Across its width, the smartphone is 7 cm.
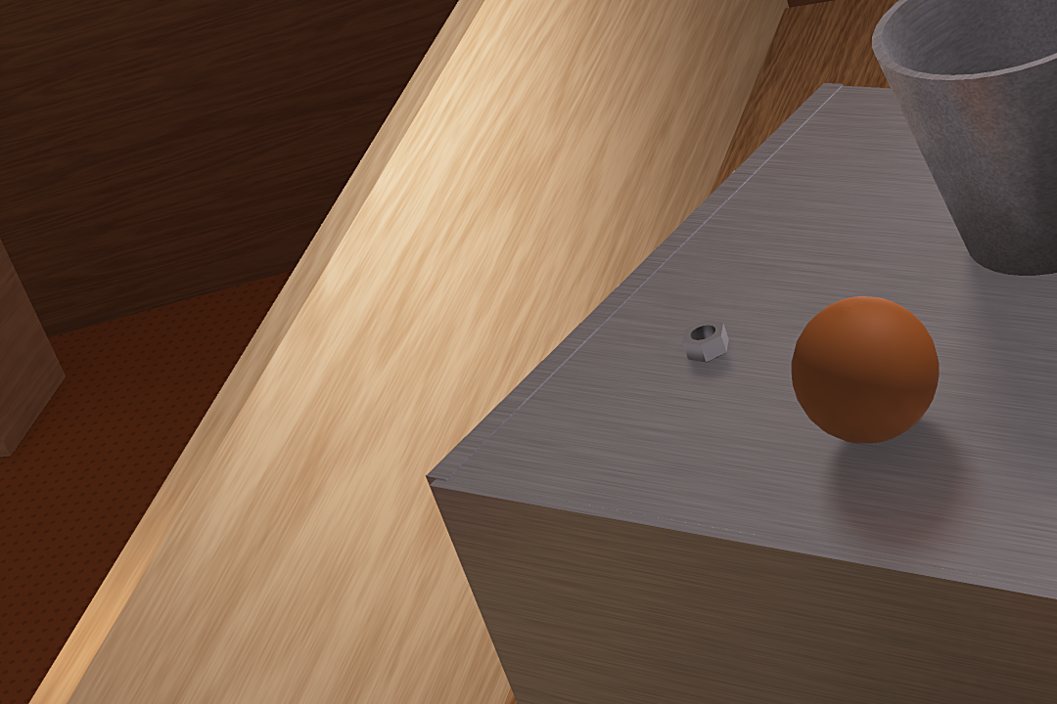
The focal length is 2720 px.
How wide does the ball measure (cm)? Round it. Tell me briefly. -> Approximately 4 cm.
